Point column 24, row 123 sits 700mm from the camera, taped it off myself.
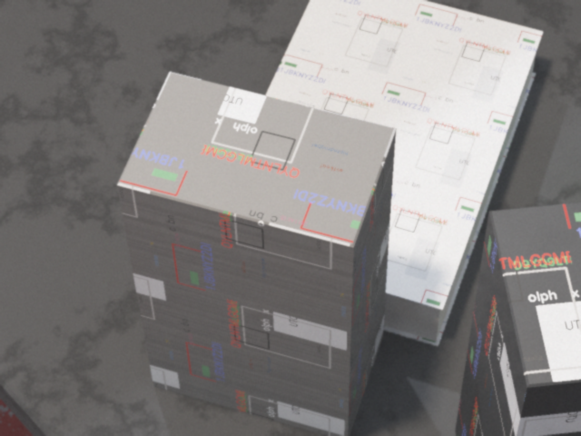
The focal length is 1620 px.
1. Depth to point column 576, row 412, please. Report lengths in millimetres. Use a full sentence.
In camera coordinates, point column 576, row 412 has a depth of 474mm.
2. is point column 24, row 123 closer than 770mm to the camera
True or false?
True
